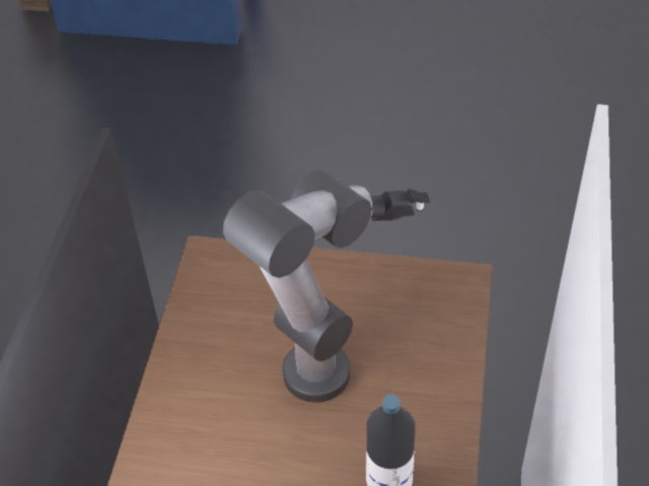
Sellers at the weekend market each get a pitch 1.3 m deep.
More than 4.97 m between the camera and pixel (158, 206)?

no

